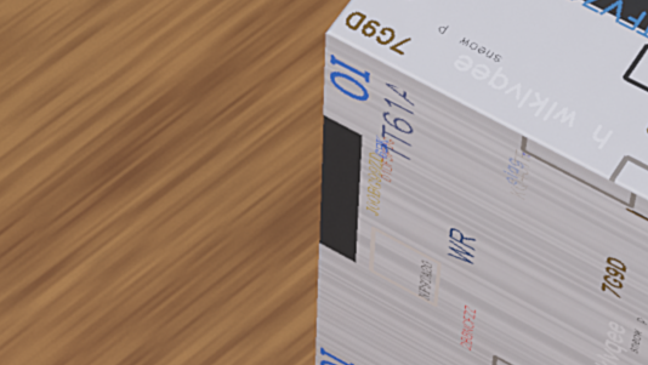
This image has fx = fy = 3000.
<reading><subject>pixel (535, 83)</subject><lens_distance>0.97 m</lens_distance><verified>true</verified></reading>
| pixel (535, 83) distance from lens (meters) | 0.97 |
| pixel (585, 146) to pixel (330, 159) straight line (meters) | 0.117 |
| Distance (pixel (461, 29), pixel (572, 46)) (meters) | 0.036 |
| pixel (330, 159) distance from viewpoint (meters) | 1.042 |
